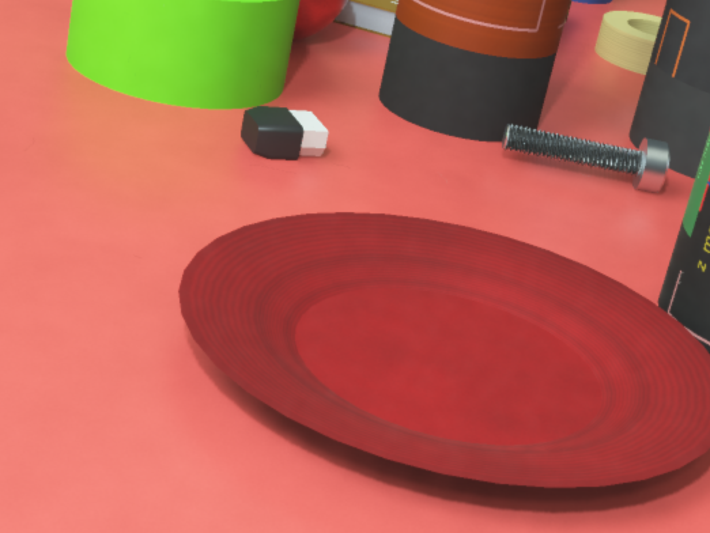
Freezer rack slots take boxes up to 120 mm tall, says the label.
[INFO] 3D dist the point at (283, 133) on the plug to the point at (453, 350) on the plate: 161 mm.
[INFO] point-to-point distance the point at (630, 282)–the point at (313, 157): 142 mm.
